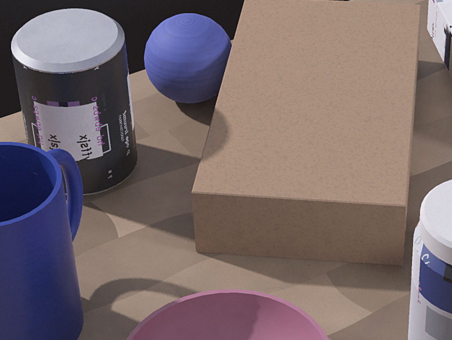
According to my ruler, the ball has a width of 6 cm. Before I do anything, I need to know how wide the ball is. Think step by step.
True size ≈ 6.0 cm (your figure)
Answer: 6.0 cm
